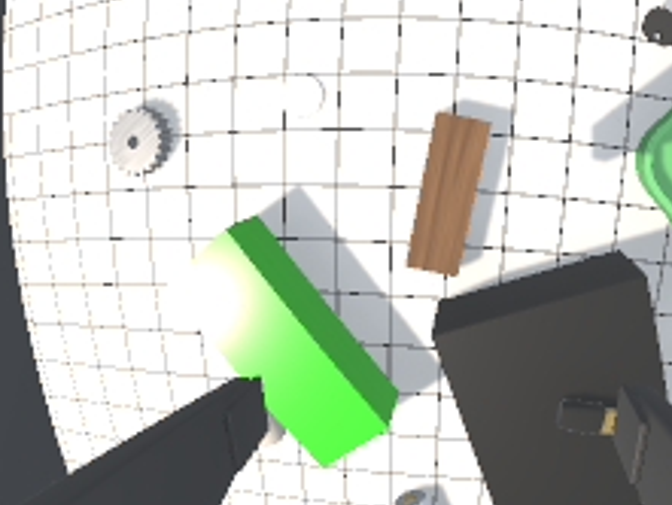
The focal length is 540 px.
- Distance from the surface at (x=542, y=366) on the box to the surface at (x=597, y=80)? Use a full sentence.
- The 3D distance between the surface at (x=542, y=366) on the box and the surface at (x=597, y=80) comes to 14.4 centimeters.
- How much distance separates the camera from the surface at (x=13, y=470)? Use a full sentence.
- The surface at (x=13, y=470) is at a depth of 48.5 centimeters.
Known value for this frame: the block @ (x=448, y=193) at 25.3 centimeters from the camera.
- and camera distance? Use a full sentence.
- Measured from the camera, the block @ (x=448, y=193) is 25.3 centimeters away.
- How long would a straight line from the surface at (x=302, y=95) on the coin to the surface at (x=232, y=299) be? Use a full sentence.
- The straight-line distance between the surface at (x=302, y=95) on the coin and the surface at (x=232, y=299) is 10.8 centimeters.
